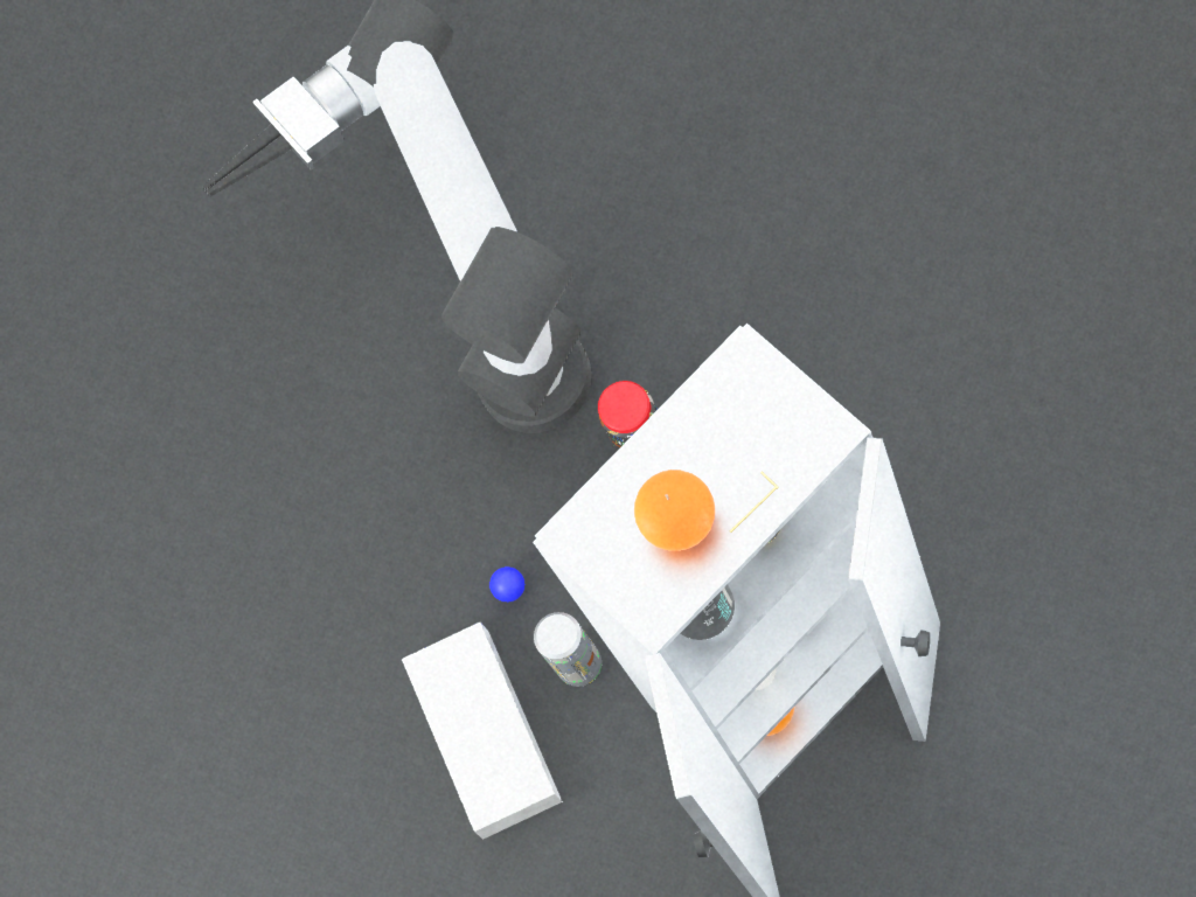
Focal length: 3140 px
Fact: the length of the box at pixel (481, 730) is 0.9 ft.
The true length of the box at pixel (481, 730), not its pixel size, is 0.9 ft.
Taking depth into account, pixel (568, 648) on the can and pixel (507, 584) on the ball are 0.7 ft apart.
